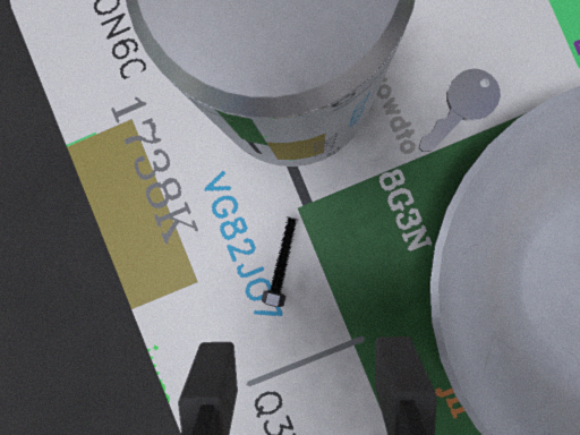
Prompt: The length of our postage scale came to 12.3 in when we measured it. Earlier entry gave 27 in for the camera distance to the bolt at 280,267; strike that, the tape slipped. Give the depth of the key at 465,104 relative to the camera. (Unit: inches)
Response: Approximately 8.5 in

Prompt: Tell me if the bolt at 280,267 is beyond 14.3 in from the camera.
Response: Nope

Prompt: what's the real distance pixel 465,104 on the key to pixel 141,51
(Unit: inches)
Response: Approximately 6.1 in

